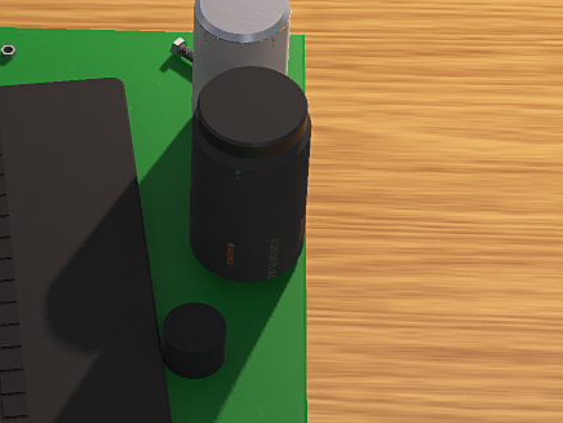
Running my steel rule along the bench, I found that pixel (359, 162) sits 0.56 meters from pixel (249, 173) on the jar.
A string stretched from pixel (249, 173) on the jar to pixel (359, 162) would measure 0.56 meters.
